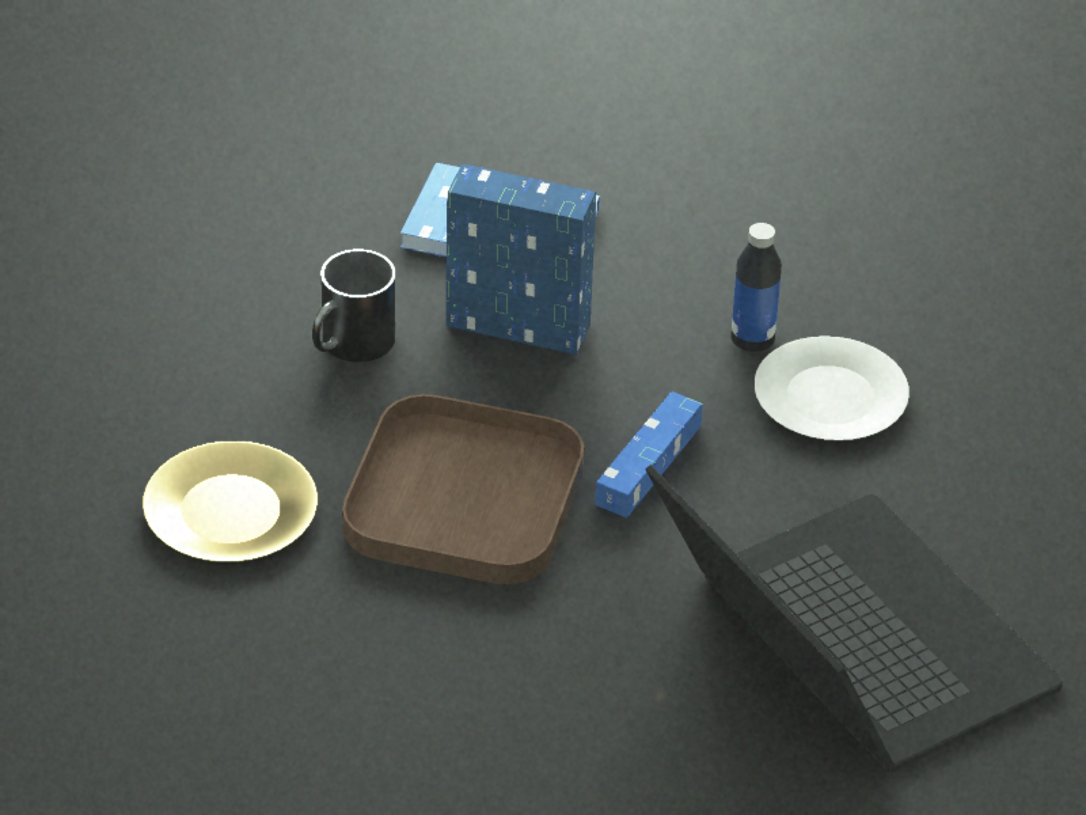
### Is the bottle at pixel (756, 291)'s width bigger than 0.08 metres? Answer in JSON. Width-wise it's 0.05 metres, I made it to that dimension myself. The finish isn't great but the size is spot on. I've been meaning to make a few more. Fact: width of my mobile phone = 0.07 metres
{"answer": false}

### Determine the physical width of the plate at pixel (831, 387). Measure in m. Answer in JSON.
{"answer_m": 0.18}

